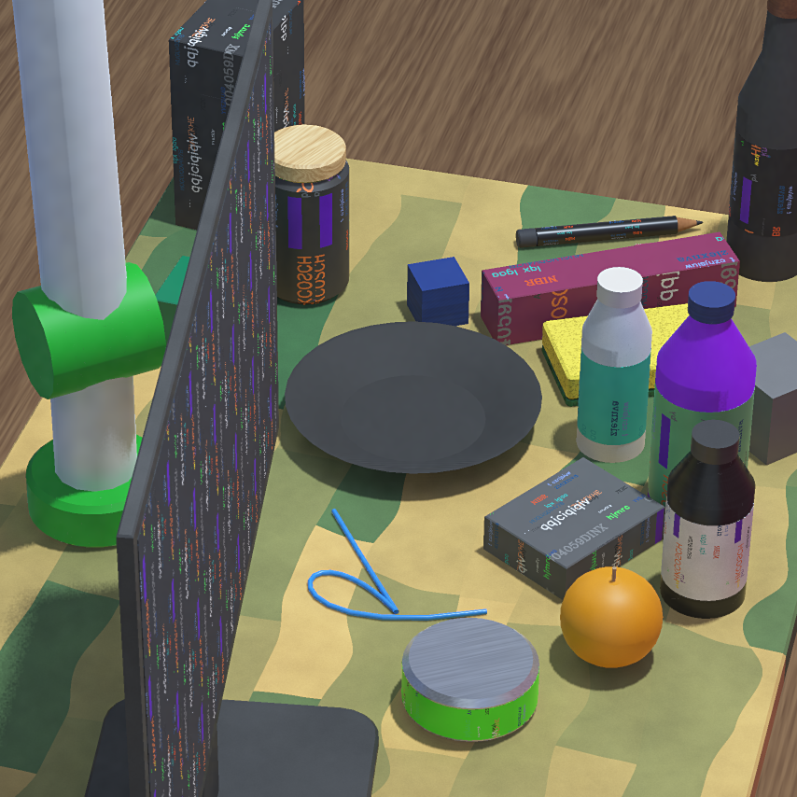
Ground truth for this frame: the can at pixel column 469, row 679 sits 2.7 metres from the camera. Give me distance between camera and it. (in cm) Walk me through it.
Distance from the camera ≈ 270.0 cm (given)
Answer: 270.0 cm
